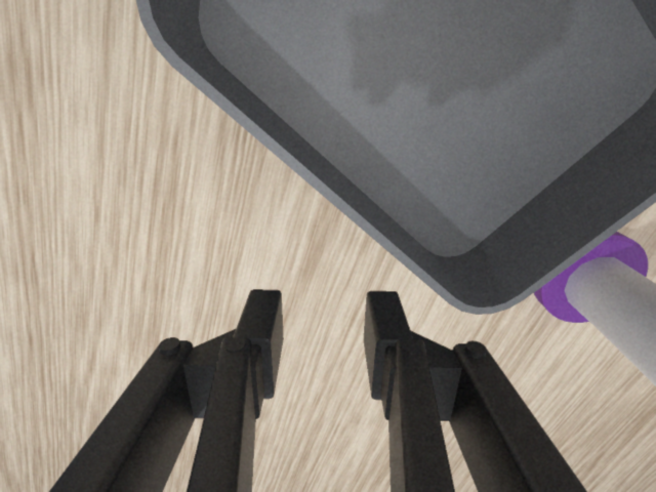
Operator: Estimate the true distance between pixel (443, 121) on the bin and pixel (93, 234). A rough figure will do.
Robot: Approximately 30 cm.
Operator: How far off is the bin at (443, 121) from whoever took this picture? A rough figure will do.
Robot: I'd estimate 26 cm.
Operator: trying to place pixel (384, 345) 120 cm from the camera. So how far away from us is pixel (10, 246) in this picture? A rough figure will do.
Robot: The camera is 31 cm from pixel (10, 246).
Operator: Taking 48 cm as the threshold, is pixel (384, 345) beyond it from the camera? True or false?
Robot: false
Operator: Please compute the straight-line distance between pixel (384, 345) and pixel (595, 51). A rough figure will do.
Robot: Straight line: 28 cm.
